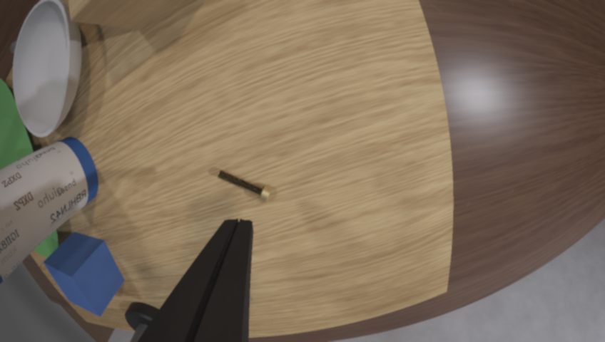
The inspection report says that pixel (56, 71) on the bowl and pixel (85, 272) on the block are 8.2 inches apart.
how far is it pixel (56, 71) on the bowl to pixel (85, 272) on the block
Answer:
8.2 inches.
